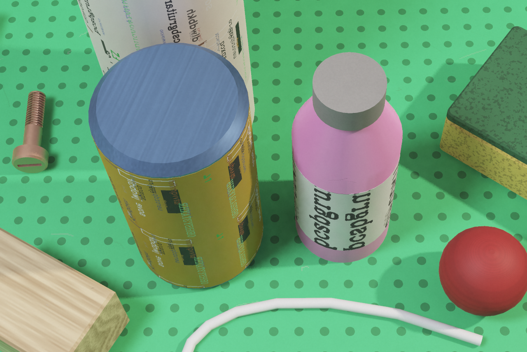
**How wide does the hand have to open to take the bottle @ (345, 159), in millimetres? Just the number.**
47

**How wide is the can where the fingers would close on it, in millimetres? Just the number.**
64

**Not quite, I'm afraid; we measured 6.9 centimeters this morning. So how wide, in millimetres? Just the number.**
69

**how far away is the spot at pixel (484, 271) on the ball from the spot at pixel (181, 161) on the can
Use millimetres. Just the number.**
164

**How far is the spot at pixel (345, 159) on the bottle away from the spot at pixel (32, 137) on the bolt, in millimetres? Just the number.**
210

